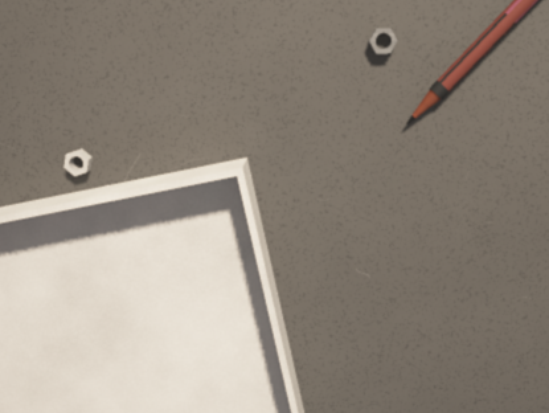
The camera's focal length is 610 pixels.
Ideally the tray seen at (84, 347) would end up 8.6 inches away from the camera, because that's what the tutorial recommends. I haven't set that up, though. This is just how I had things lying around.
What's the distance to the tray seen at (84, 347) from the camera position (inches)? Roughly 11.1 inches.
